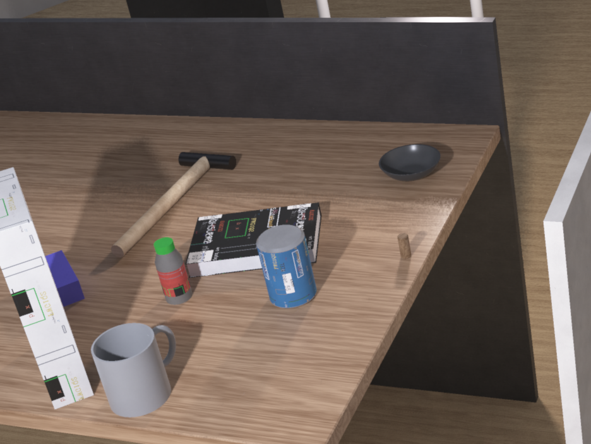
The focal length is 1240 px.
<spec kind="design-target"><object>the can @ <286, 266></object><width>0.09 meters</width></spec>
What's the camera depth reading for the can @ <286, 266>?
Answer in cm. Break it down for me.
Real size ≈ 7.2 cm
Edge pixels: (263, 272), (310, 260)
Size in the image = √((310 − 263)² + (272 − 260)²) = 49 px
Distance from the camera = focal length × real size ÷ size in the image = 1240 × 7.2 ÷ 49 = 182.2 cm
